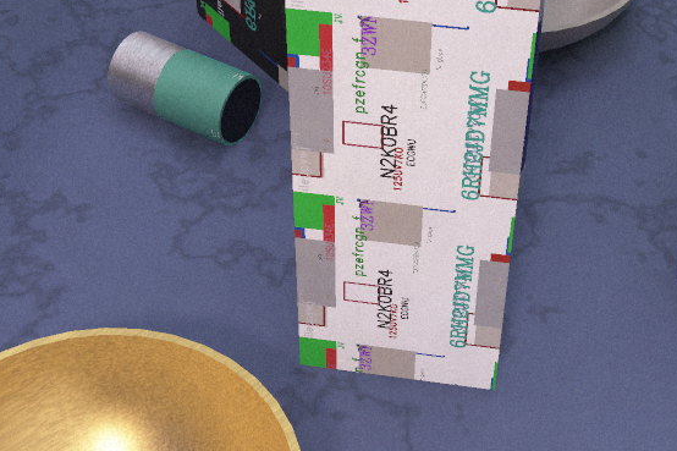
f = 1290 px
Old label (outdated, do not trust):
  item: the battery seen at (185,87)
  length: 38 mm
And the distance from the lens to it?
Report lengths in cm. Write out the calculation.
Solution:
Real size ~ 6.8 cm
Opposite edges: (111, 59), (255, 116)
Apparent size = sqrt((255 - 111)**2 + (116 - 59)**2) = 155 px
Depth = focal length * real size / apparent size = 1290 * 6.8 / 155 = 56.6 cm
